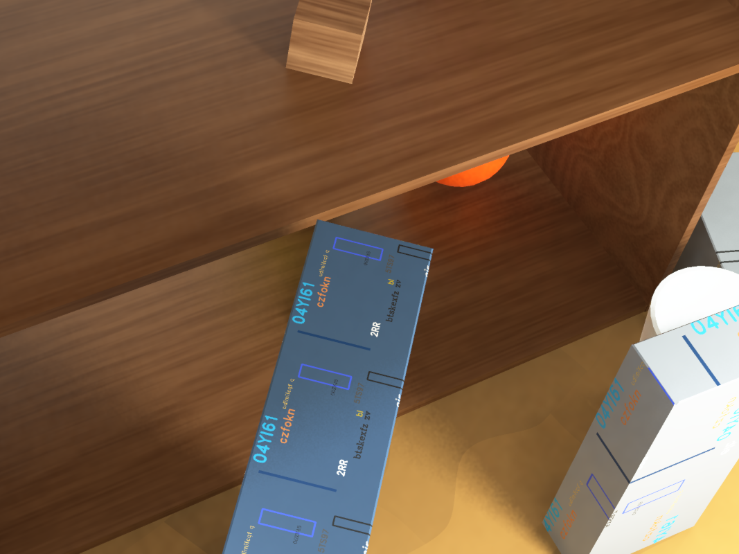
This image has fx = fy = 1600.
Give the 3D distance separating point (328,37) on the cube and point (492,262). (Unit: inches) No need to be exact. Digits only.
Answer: 12
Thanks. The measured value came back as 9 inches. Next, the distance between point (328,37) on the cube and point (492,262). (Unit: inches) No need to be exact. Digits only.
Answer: 9
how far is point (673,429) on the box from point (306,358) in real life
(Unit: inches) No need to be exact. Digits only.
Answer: 7
